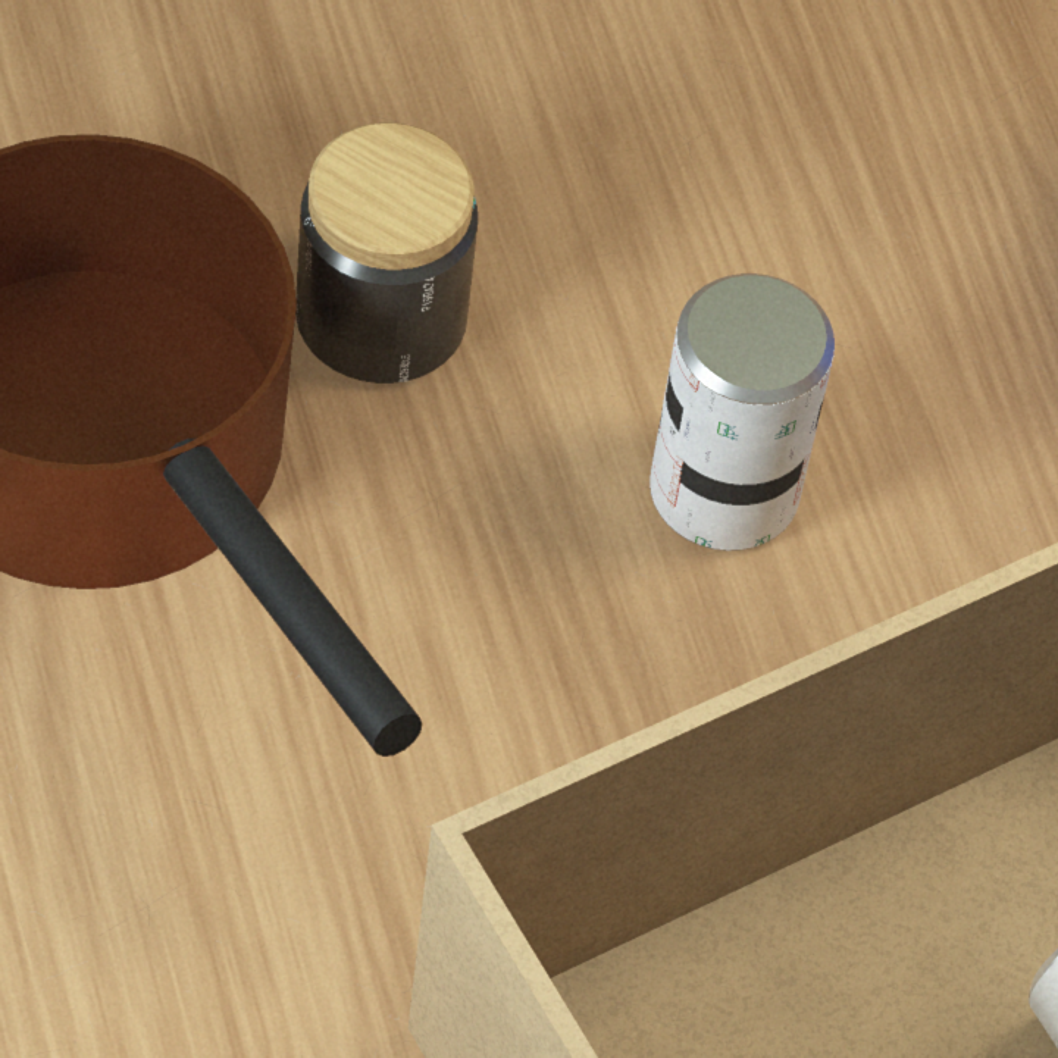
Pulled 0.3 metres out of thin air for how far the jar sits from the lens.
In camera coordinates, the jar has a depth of 1.8 metres.
